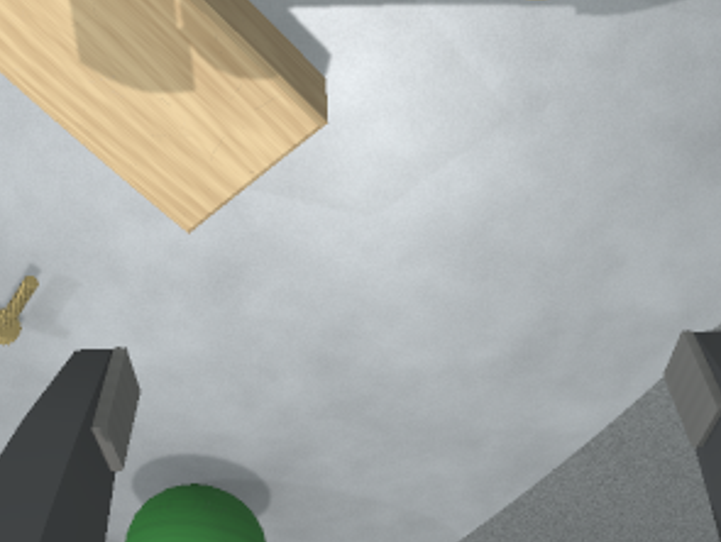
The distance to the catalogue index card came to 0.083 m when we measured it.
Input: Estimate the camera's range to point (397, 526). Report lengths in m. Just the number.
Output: 0.31
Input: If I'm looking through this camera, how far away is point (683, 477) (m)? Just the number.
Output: 1.659
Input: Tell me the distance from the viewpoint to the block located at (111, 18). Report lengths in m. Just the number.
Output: 0.131
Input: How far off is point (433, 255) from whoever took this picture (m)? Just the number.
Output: 0.209
